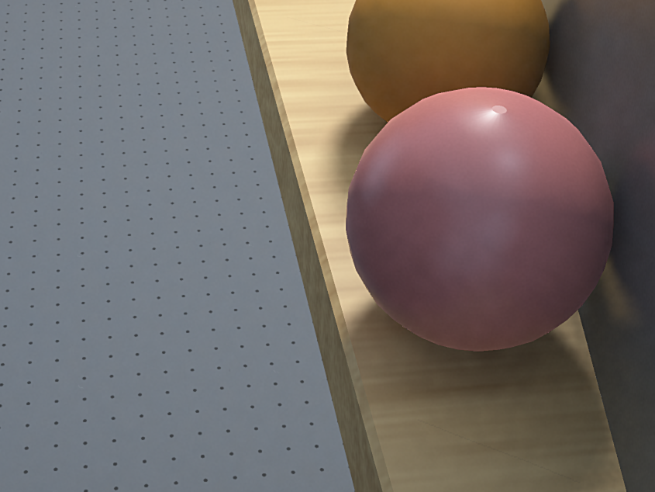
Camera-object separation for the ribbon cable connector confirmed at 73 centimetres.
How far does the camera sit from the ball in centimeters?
24.1
